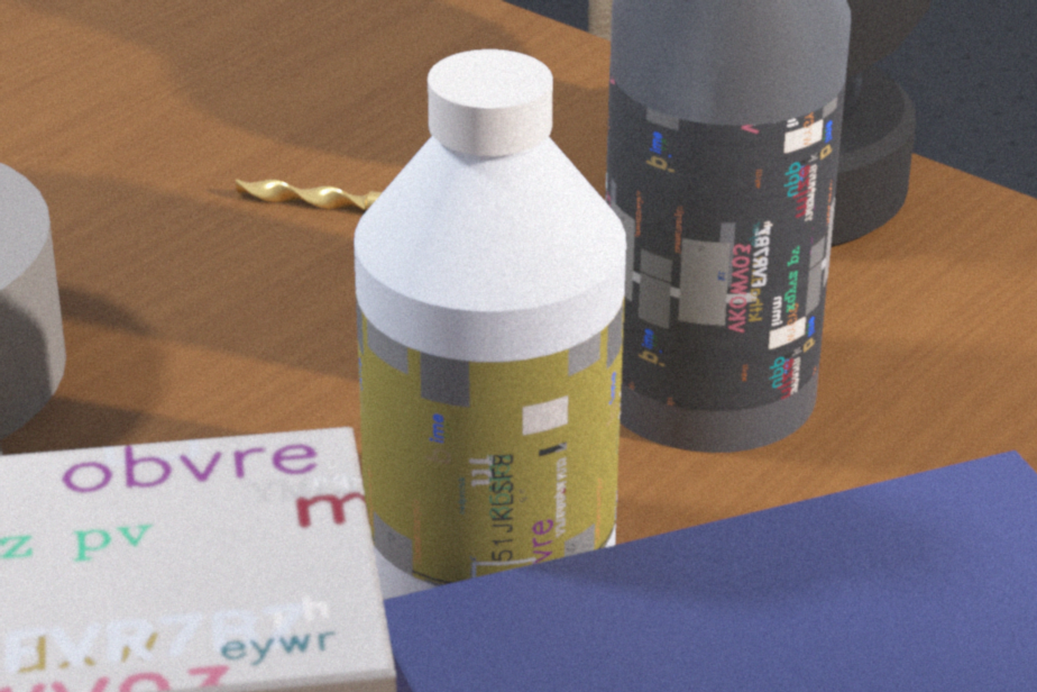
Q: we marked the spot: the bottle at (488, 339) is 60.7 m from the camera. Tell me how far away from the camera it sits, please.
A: Roughly 60.7 centimetres. The 60.7 m figure must have the wrong number or unit.
